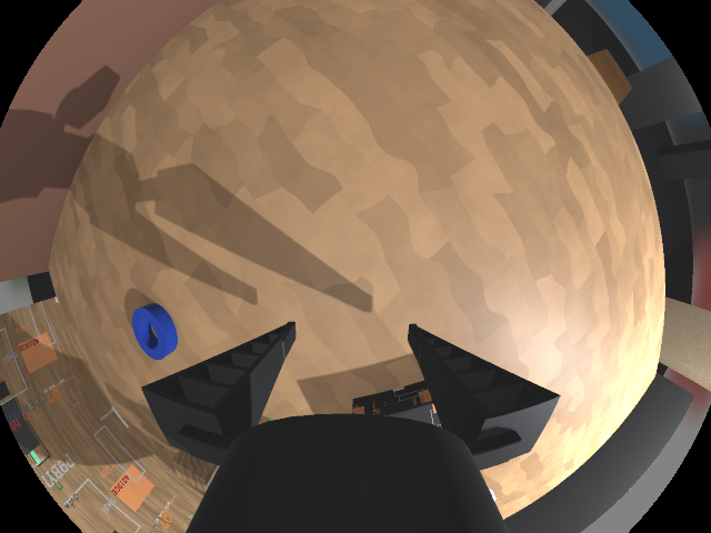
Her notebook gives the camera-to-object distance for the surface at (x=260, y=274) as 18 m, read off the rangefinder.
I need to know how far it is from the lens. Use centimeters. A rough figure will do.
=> It looks closer to 18 cm, so I'd double-check that 18 m.
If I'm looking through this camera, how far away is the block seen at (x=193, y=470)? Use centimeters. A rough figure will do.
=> That's 17 cm.
